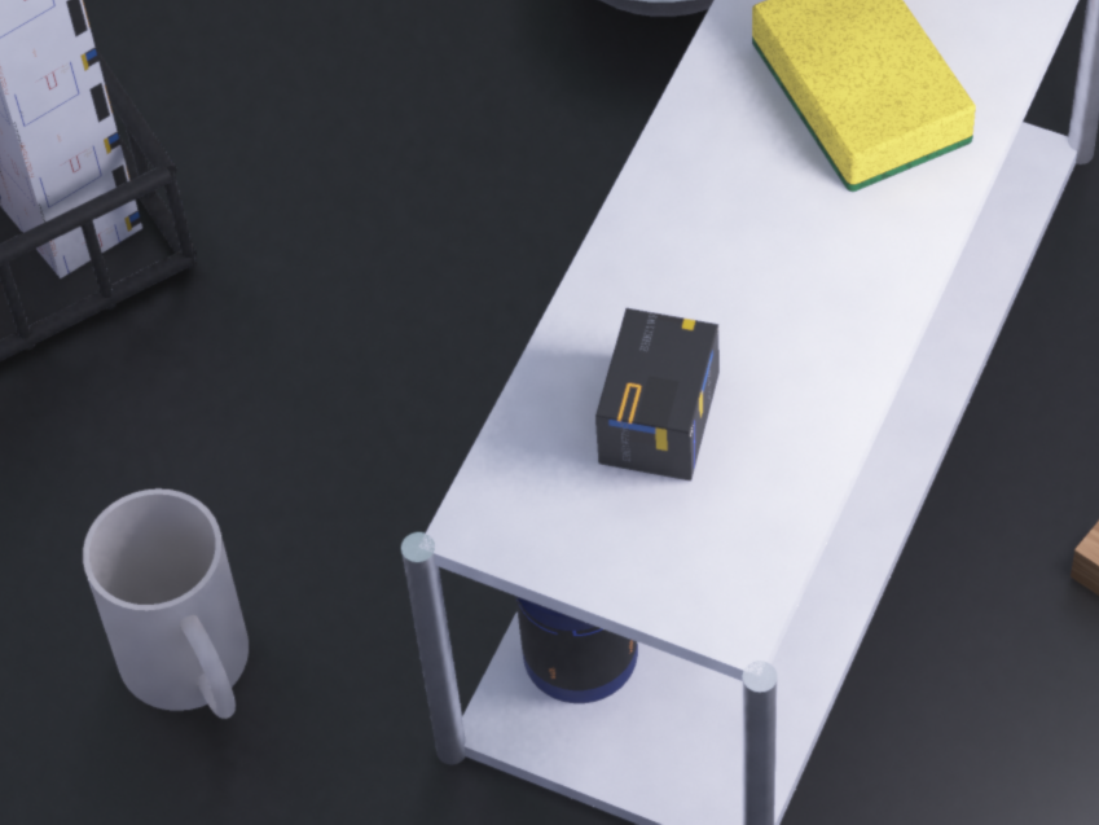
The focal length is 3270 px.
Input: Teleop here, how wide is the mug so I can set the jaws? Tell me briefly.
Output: I'd estimate 0.07 m.
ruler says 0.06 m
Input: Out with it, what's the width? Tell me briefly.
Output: 0.06 m wide.
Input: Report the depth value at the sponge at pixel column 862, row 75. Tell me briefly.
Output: The camera is 1.44 m from the sponge at pixel column 862, row 75.
